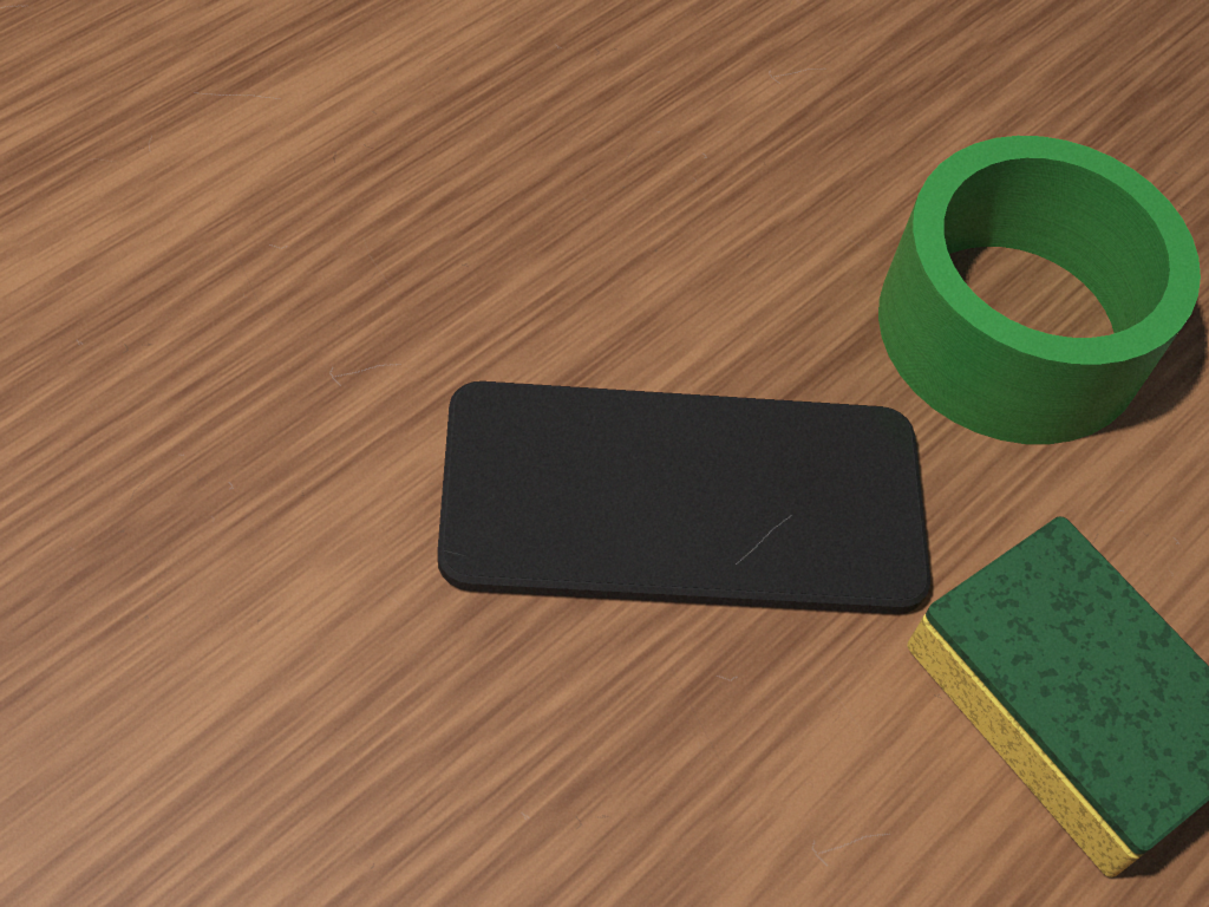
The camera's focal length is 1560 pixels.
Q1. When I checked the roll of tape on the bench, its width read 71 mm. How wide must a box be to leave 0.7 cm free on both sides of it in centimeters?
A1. 8.5 cm

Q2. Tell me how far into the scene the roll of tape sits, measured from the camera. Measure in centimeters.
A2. 43.4 cm

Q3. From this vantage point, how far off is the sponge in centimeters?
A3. 35.1 cm

